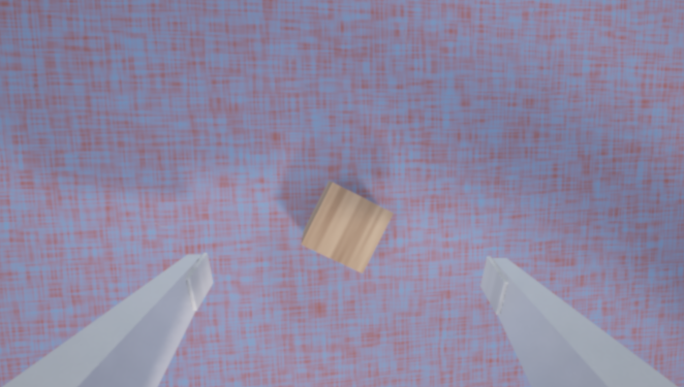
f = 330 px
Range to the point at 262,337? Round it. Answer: 18 centimetres.
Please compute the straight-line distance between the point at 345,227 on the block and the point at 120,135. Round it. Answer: 13 centimetres.
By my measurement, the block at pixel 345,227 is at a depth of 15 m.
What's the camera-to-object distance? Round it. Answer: About 15 centimetres, going by the photo. Is 15 m a typo?
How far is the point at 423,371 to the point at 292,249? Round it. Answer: 11 centimetres.
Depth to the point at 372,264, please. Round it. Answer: 19 centimetres.
